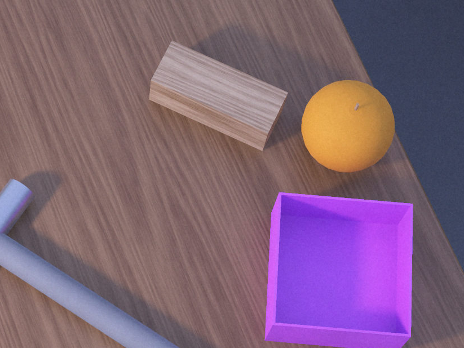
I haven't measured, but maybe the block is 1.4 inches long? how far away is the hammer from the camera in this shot approx. 45.4 inches
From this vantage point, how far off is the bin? approx. 46.8 inches
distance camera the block approx. 47.2 inches
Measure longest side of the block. approx. 4.5 inches
